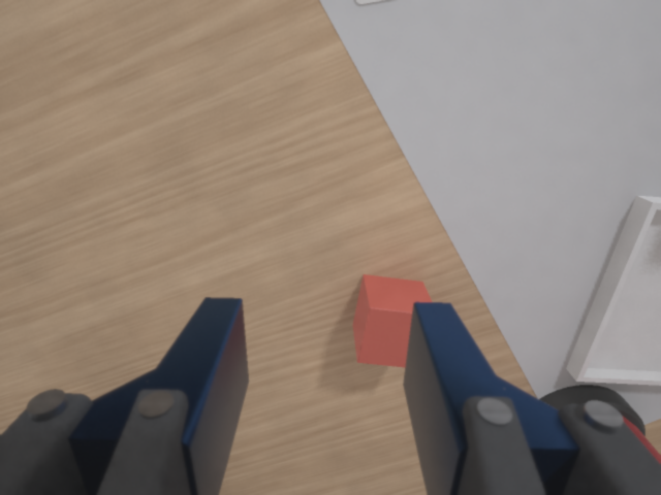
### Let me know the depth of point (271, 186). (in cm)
23.6 centimetres.

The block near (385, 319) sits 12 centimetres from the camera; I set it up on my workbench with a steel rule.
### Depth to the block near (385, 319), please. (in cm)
The depth is 12 centimetres.

